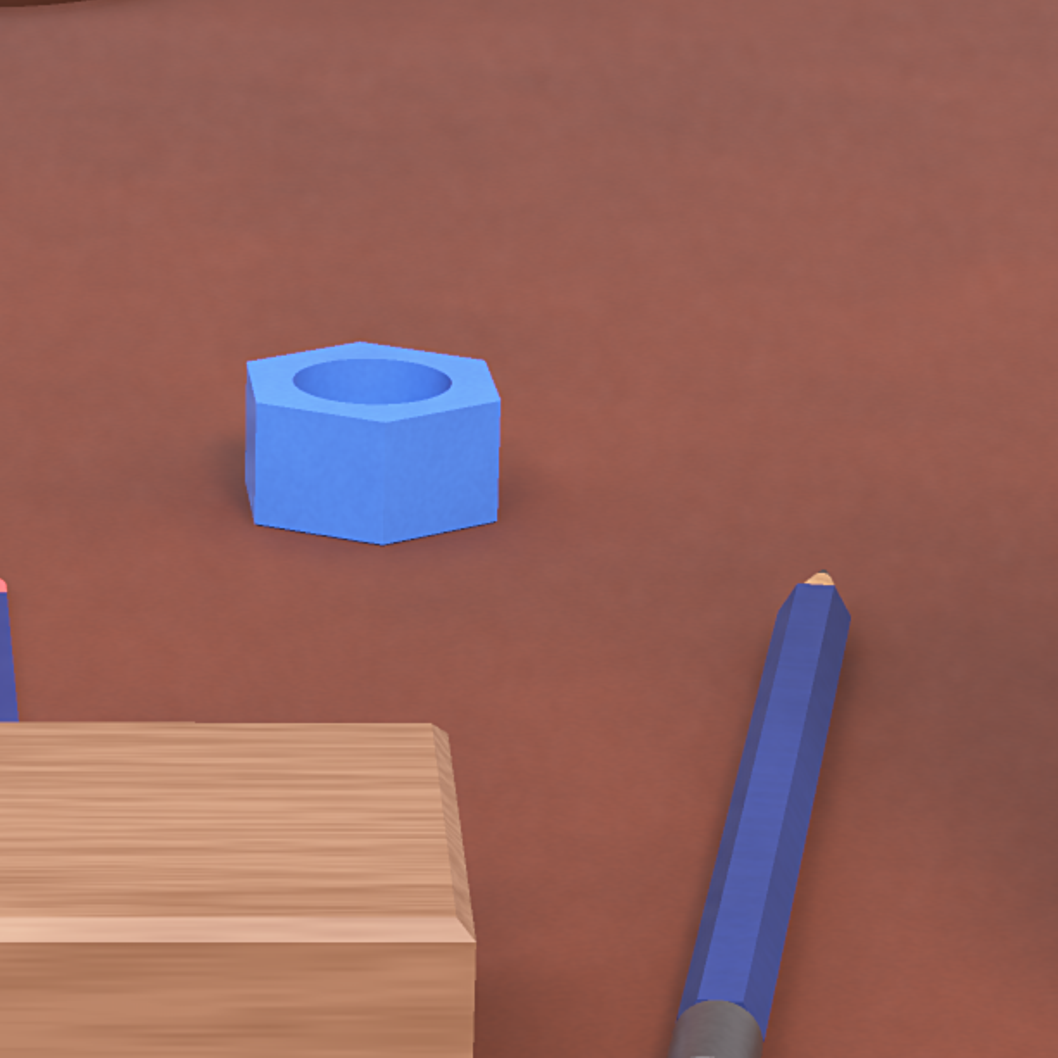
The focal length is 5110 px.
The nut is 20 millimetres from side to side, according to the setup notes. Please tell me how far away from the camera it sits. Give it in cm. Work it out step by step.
Real size = 2.0 cm (as stated)
Edge pixels: (245, 440), (497, 447)
Apparent size = sqrt((497 - 245)^2 + (447 - 440)^2) = 252 px
Depth = focal length * real size / apparent size = 5110 * 2.0 / 252 = 40.6 cm
